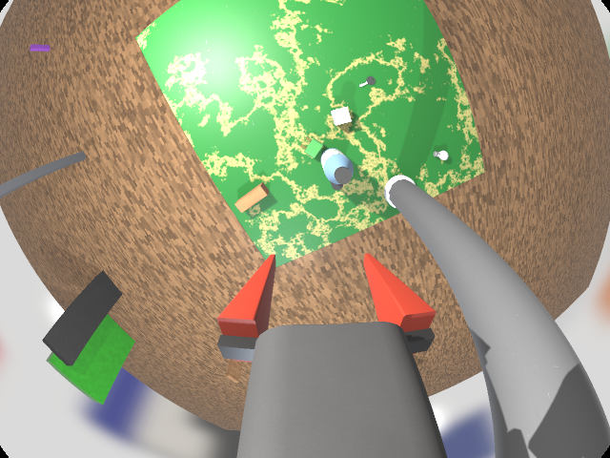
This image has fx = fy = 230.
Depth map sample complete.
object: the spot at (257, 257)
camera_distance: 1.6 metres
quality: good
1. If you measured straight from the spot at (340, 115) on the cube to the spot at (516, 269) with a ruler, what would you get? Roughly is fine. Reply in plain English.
I get 2.58 metres.
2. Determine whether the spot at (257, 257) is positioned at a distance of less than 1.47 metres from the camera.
No.
